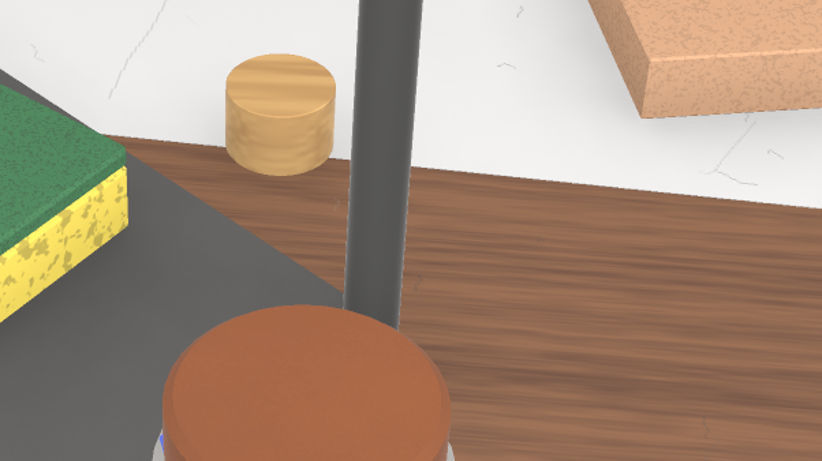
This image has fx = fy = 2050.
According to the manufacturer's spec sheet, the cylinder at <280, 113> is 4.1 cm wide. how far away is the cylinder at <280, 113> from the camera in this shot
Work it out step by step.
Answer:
True span = 4.1 cm (as stated)
Endpoints: (225, 114), (333, 114)
Span in pixels = 333 - 225 = 108 px
Depth = focal length · true span / span in pixels = 2050 · 4.1 / 108 = 77.8 cm
